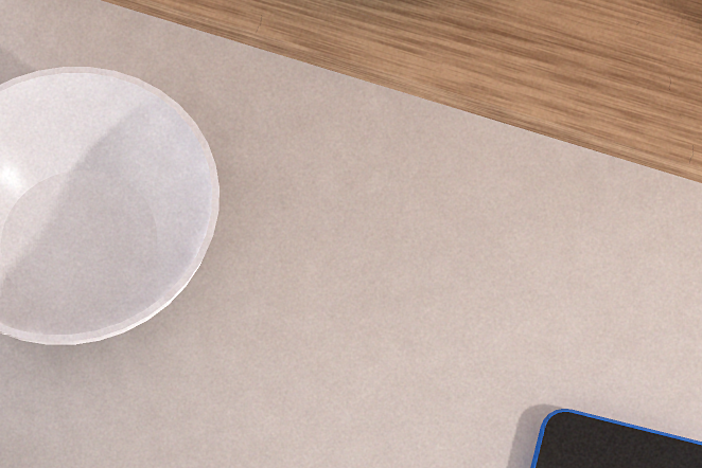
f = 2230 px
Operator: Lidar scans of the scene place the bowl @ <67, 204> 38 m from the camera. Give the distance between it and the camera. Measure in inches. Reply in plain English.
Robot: That 38 m doesn't fit this picture. I'd estimate 37.7 inches.
